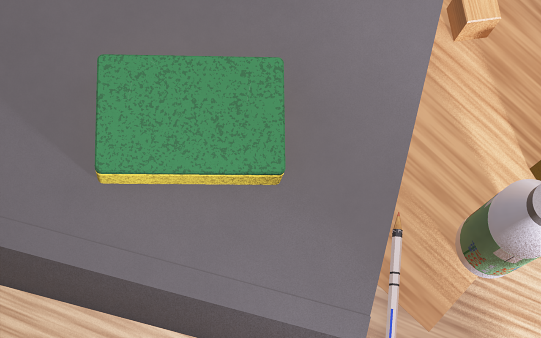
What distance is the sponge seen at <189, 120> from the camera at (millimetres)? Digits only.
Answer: 639
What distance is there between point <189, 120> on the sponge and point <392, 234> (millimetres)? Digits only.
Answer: 289
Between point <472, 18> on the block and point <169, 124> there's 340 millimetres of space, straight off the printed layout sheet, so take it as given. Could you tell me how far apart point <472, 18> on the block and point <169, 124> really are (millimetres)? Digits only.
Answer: 340
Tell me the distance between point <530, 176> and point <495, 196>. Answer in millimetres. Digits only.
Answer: 115
